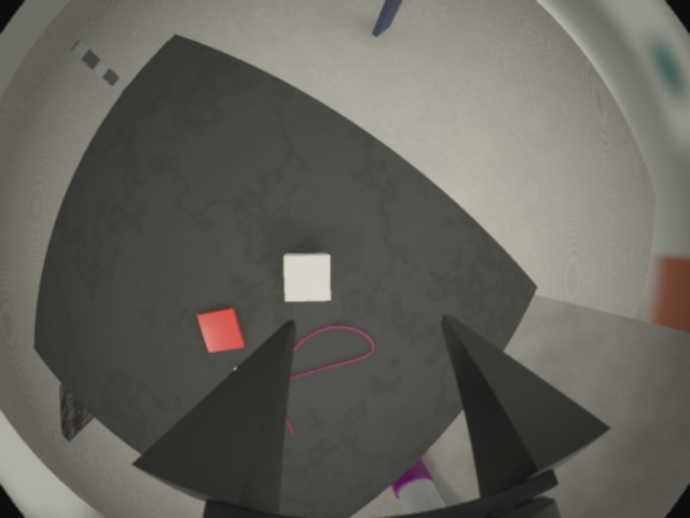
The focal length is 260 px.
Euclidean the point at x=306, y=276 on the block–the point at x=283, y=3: 188.6 cm
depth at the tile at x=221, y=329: 30.9 cm
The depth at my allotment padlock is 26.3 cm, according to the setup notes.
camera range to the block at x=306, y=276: 28 cm
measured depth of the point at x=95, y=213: 26.8 cm
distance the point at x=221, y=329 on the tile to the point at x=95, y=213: 29.4 cm
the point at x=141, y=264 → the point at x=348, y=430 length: 41.2 cm
